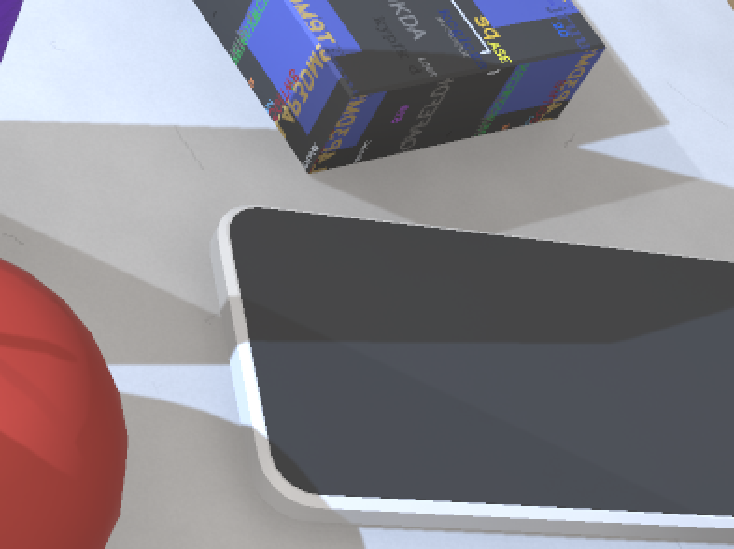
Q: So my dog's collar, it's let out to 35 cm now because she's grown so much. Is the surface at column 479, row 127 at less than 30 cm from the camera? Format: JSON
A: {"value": false}
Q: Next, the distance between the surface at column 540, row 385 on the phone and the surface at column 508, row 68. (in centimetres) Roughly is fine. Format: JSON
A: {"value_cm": 8}
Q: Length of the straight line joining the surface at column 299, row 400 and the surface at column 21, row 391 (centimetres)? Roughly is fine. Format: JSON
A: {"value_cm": 10}
